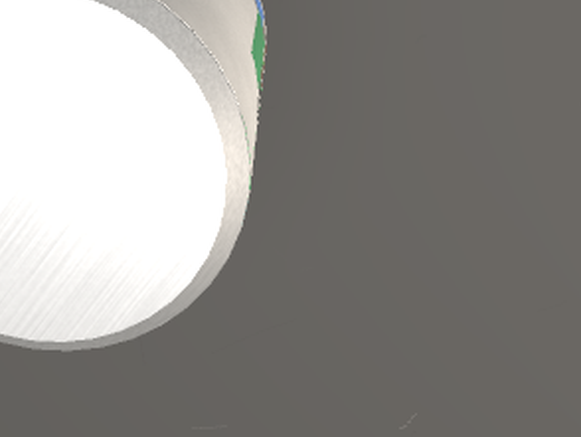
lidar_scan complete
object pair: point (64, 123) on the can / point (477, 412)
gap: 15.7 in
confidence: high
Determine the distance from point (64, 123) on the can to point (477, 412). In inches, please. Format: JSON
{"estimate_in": 15.7}
